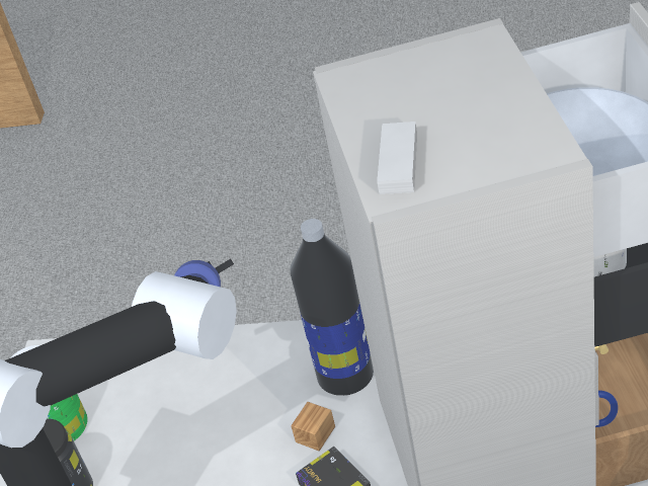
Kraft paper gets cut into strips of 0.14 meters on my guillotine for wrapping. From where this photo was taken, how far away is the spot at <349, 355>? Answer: Close to 1.76 meters.
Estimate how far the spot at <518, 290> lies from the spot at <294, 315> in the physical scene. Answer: About 1.68 meters.
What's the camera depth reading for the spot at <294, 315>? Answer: Looks like 2.93 meters.
